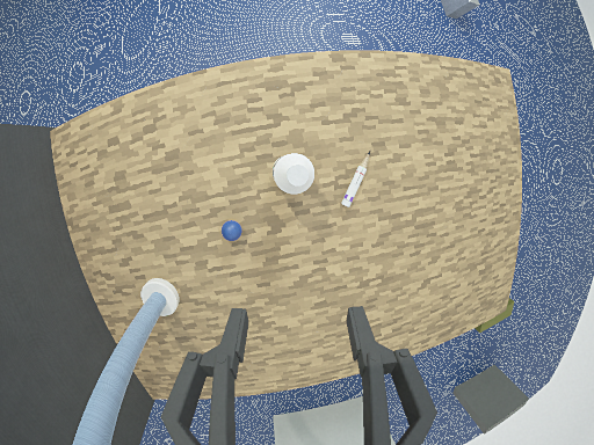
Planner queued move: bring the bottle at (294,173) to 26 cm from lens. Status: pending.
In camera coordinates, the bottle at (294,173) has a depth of 35 cm.
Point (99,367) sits 43 cm from the camera.
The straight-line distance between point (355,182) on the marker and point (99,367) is 74 cm.
